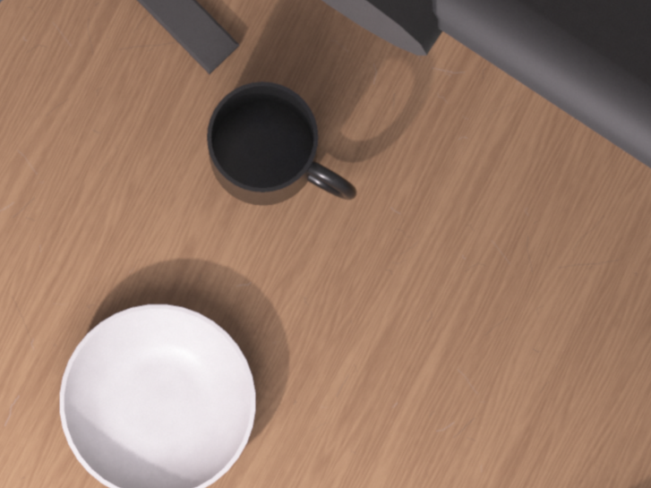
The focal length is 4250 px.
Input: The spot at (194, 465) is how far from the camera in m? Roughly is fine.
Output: 3
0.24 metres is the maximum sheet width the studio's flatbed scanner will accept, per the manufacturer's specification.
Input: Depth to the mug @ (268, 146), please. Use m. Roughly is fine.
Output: 3
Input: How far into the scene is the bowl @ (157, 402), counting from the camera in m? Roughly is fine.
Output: 3
